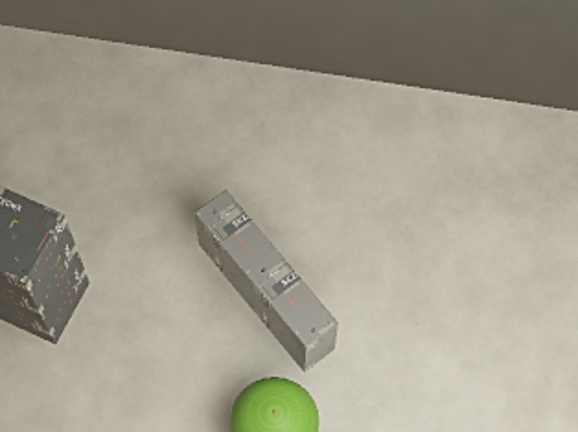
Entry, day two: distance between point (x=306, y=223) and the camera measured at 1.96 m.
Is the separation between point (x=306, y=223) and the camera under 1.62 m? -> nope
